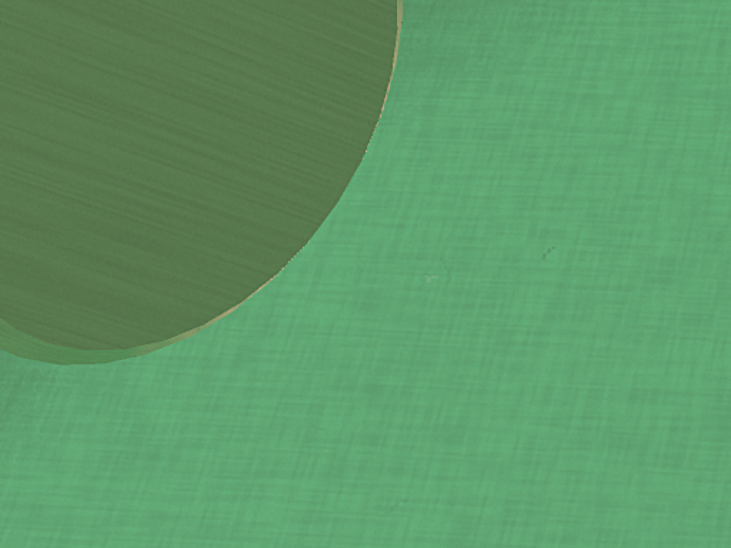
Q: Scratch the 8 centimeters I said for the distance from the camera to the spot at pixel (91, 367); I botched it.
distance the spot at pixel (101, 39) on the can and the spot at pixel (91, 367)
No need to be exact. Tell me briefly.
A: Looks like 30 centimeters.
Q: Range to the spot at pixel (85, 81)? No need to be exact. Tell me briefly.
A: Depth: 58 centimeters.
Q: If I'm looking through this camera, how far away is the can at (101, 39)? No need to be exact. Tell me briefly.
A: Depth: 58 centimeters.
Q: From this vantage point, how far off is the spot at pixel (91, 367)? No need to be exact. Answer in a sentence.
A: It's 87 centimeters away.
